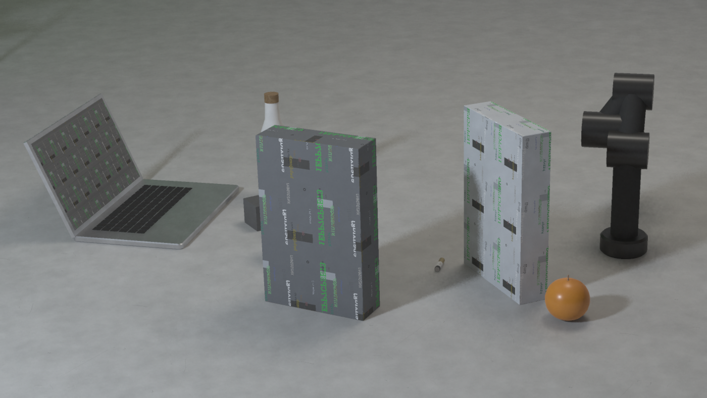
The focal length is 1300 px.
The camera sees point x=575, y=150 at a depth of 9.9 ft.
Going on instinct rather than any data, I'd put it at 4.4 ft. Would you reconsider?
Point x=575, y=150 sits 9.9 ft from the camera.
